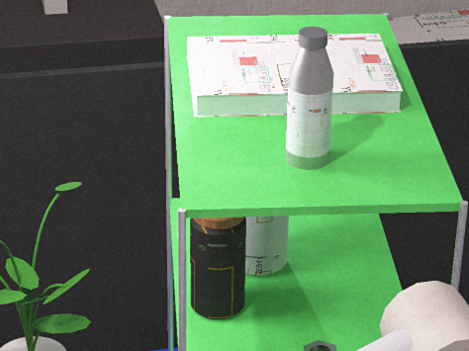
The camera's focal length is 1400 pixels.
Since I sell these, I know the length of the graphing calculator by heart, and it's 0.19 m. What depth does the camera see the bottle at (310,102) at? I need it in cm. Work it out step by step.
Actual size ≈ 15.4 cm
Opposite edges: (307, 169), (313, 27)
Size in pixels = sqrt((313 - 307)^2 + (169 - 27)^2) = 142 px
Depth = focal length * actual size / size in pixels = 1400 * 15.4 / 142 = 151.8 cm
